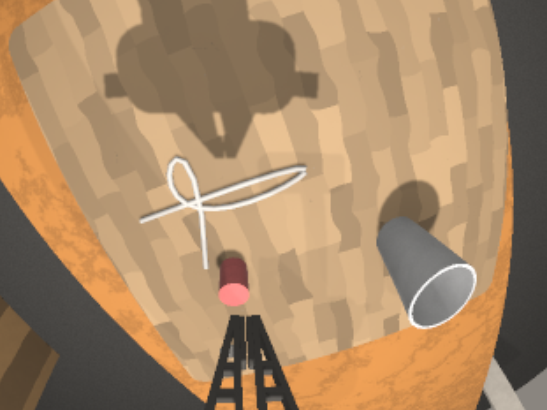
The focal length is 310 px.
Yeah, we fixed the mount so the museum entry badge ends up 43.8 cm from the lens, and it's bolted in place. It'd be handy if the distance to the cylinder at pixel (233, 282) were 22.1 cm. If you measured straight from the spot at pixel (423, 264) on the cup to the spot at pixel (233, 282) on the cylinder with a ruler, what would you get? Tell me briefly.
15.5 cm or so.
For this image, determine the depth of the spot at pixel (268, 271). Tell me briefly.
30 cm.
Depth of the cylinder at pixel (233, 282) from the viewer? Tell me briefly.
Around 25.4 cm.
